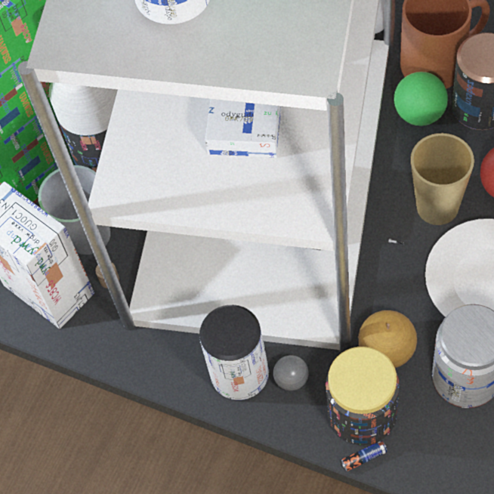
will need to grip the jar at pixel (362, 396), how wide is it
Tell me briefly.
The true width of the jar at pixel (362, 396) is 0.07 m.
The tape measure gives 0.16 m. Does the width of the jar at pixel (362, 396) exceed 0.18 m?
nope
